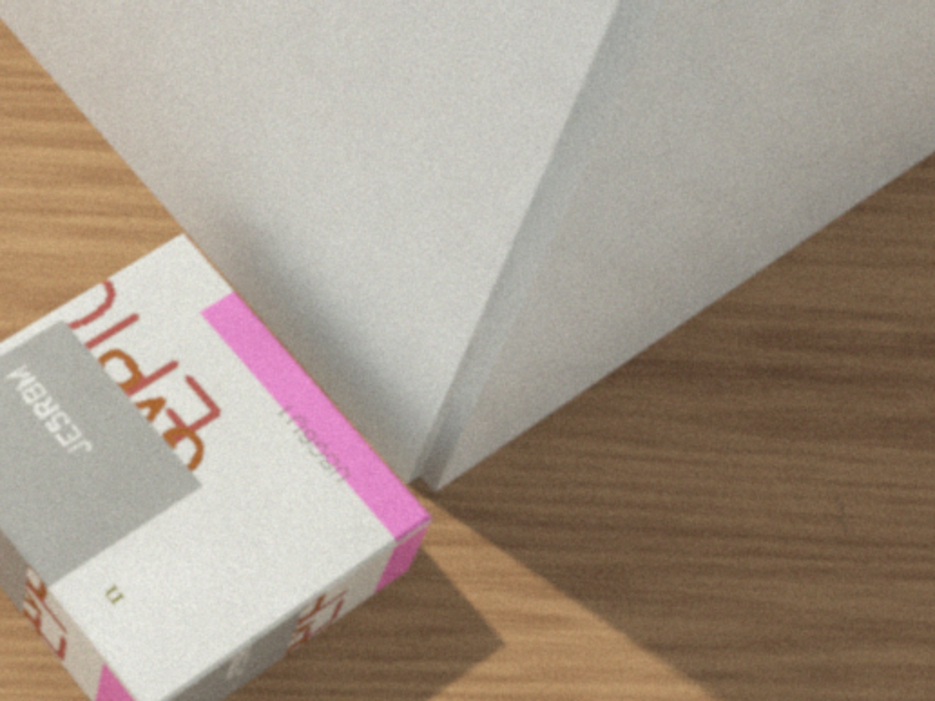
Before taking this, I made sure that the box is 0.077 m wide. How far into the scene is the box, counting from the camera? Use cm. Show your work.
True size = 7.7 cm (as stated)
Endpoints: (11, 600), (302, 369)
Size in the image = sqrt((302 - 11)^2 + (600 - 369)^2) = 372 px
Focal length ≈ 2270 px
Depth = focal length * true size / size in the image = 2270 * 7.7 / 372 = 47.0 cm
